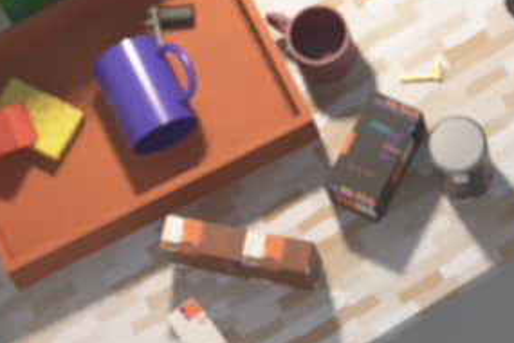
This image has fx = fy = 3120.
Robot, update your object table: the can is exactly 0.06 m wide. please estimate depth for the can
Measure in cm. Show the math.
Real span = 6.0 cm (your figure)
Edges: (431, 165), (488, 151)
Apparent span = sqrt((488 - 431)^2 + (165 - 151)^2) = 59 px
Depth = focal length * real span / apparent span = 3120 * 6.0 / 59 = 317.3 cm
